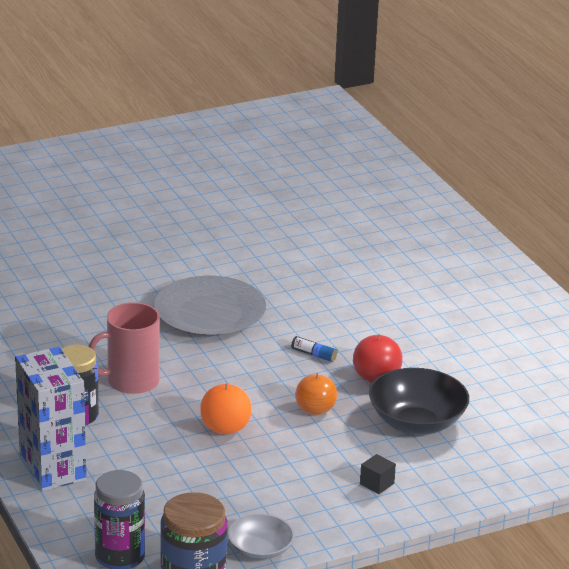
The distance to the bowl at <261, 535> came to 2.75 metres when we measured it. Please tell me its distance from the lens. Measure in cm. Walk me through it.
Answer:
Depth ≈ 275.0 cm (from the question)
There's nothing to calculate: the depth is 275.0 cm.
